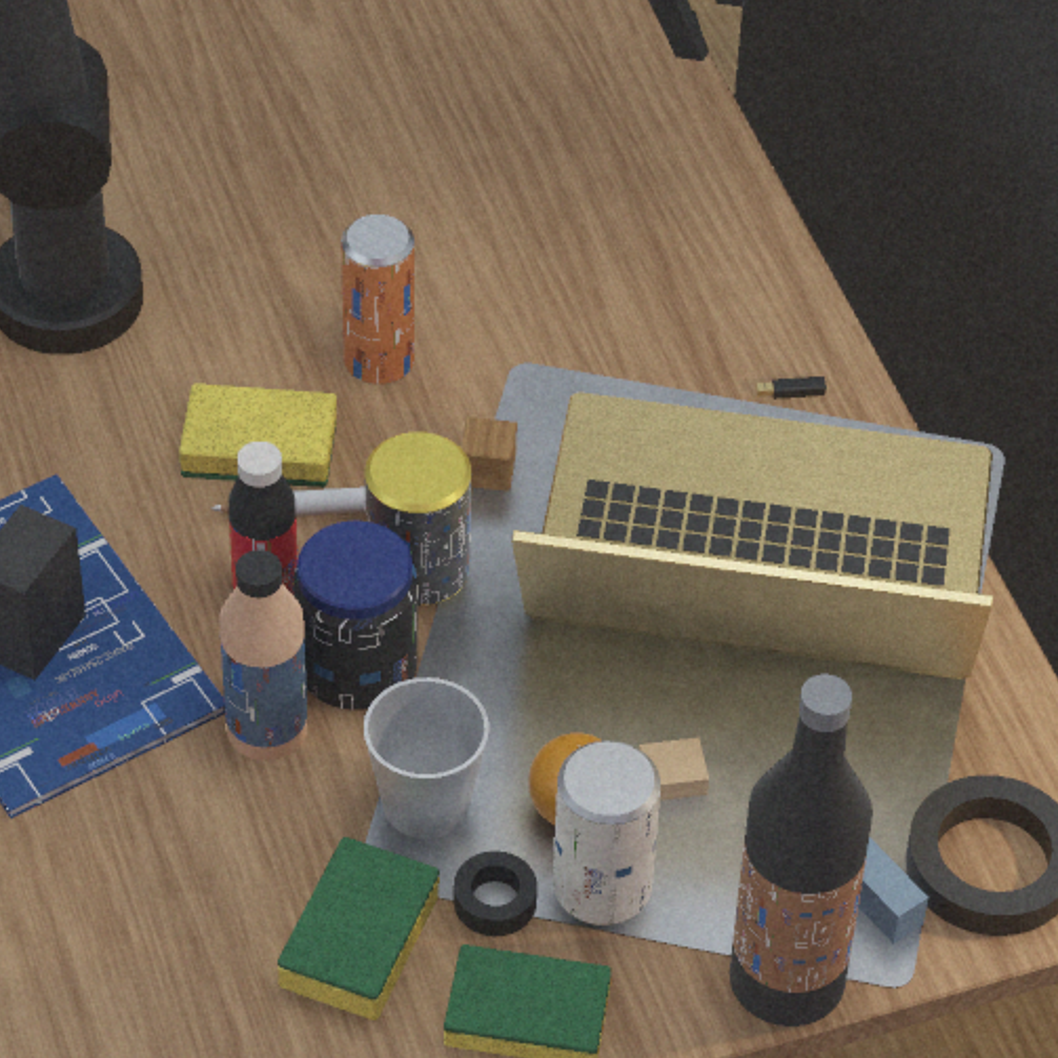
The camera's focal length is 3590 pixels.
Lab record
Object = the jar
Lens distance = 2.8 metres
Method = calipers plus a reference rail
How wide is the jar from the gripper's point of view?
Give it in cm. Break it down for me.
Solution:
Distance = 280.0 cm, as given
Edge pixels: (303, 615), (415, 615)
Size in the image = 415 - 303 = 112 px
Actual size = distance × size in the image / focal length = 280.0 × 112 / 3590 = 8.7 cm
